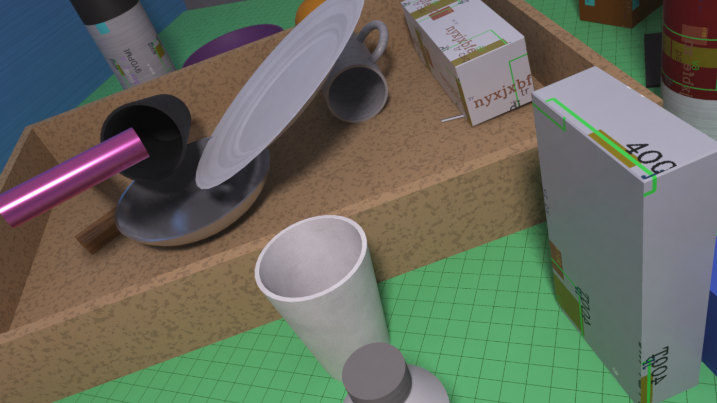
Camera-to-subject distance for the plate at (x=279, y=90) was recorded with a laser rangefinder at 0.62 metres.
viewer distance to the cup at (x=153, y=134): 0.689 metres
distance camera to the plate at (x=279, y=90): 0.62 metres
